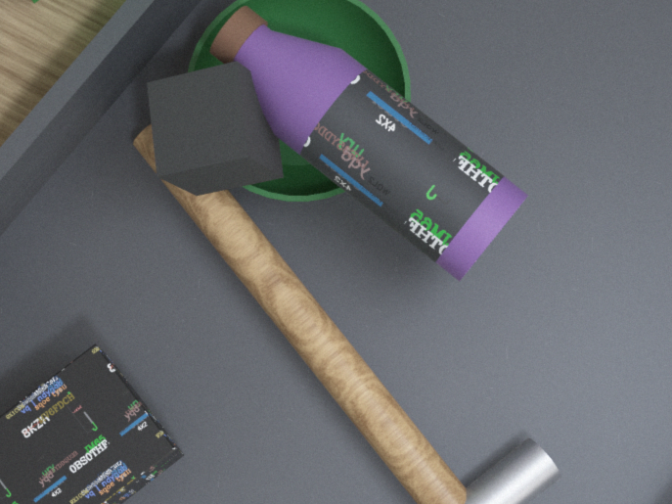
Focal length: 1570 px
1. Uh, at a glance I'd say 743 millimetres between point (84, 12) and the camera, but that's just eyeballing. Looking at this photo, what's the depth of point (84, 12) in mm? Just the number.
874
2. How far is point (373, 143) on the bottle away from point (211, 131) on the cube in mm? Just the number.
78
